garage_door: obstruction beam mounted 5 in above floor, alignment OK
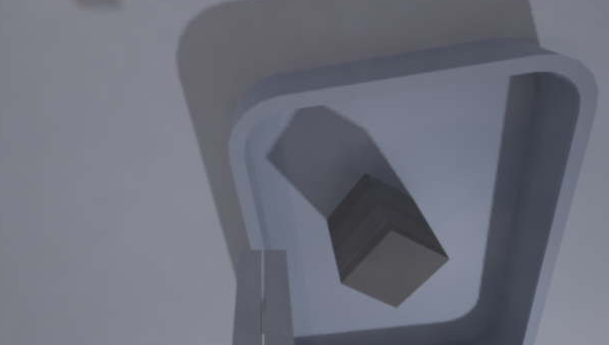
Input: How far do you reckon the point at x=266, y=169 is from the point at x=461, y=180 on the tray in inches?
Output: Approximately 4 in
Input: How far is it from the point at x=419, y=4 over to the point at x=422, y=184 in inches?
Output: Approximately 4 in
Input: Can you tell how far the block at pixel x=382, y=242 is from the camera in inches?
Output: Approximately 7 in
